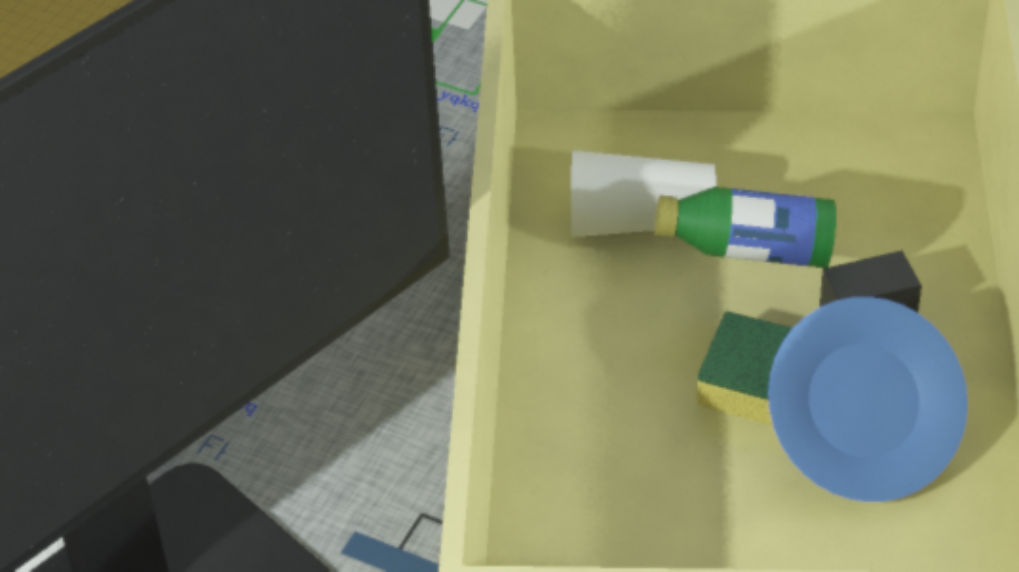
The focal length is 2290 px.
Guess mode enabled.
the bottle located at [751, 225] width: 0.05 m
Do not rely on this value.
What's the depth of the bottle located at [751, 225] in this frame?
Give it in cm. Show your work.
Actual span ≈ 5.0 cm
Endpoints: (741, 259), (749, 191)
Span in pixels = √((749 − 741)² + (259 − 191)²) = 68 px
Depth = focal length × actual span / span in pixels = 2290 × 5.0 / 68 = 168.4 cm
